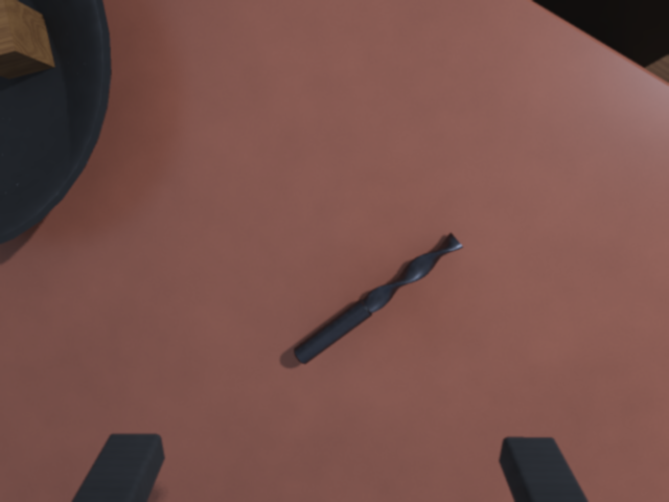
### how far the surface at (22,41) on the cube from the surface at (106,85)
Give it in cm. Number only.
5.2

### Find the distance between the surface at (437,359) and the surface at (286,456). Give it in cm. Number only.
8.8

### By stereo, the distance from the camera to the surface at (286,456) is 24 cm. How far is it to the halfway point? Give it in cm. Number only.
12

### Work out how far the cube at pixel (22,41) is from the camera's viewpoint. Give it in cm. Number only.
21.3

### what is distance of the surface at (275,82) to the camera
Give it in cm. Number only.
22.4

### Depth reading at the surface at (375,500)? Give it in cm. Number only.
23.6

